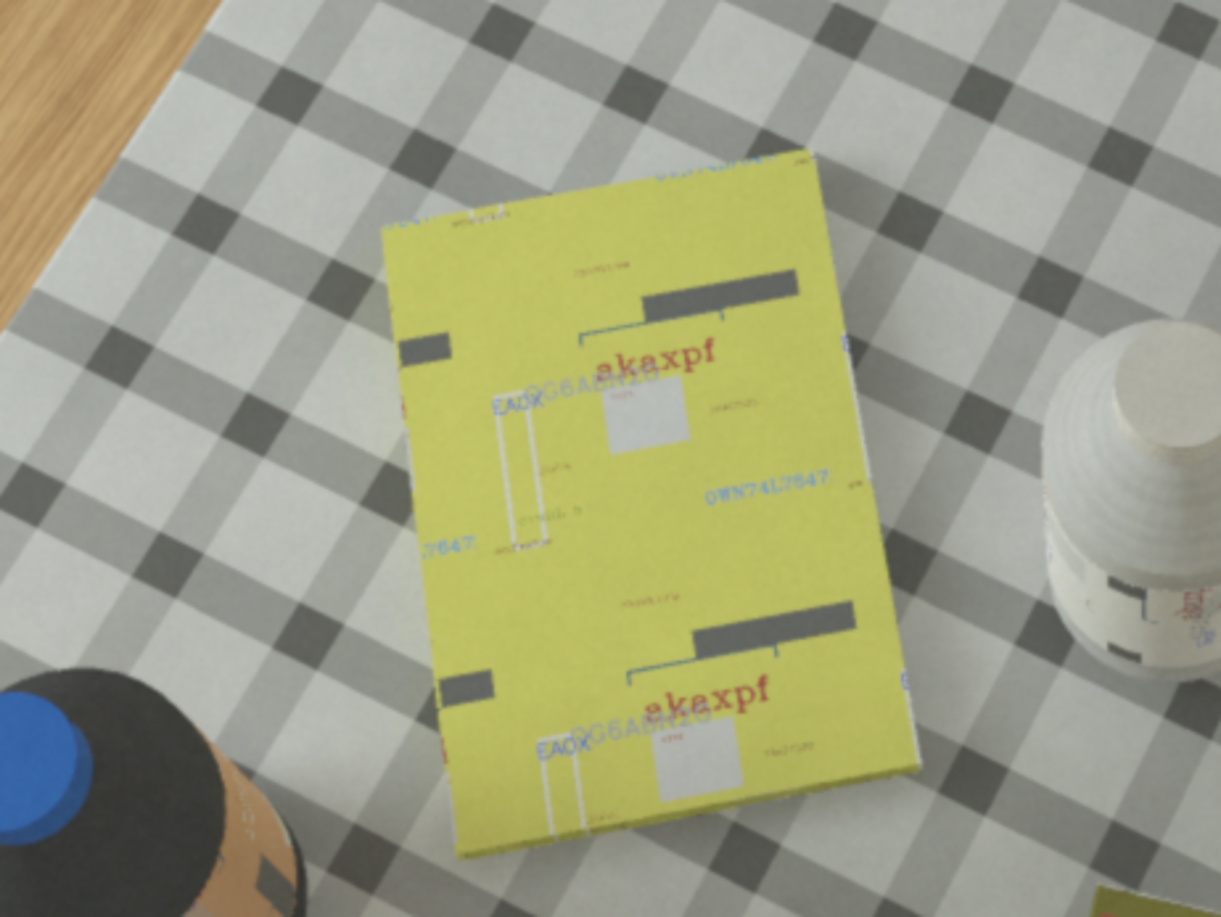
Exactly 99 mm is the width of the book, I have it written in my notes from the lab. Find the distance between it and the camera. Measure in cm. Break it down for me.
Actual span = 9.9 cm (as stated)
Opposite edges: (419, 542), (867, 464)
Apparent span = √((867 - 419)² + (542 - 464)²) = 455 px
Focal length ≈ 3490 px
Depth = focal length × actual span / apparent span = 3490 × 9.9 / 455 = 75.9 cm
